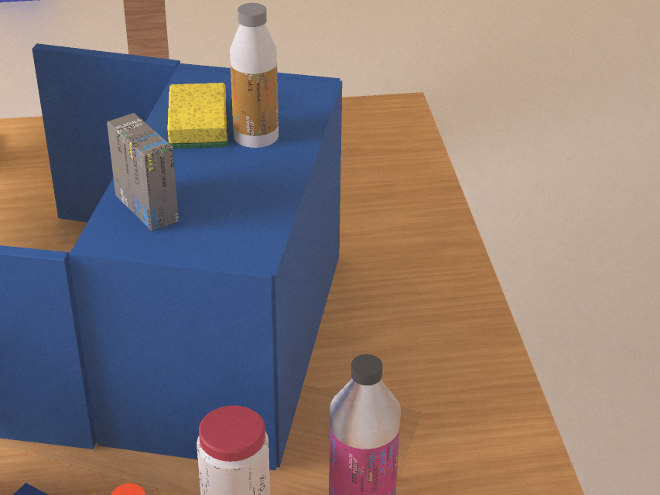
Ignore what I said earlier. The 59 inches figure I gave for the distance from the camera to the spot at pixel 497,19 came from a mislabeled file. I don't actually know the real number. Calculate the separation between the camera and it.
155.3 inches

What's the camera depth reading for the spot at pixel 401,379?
56.1 inches

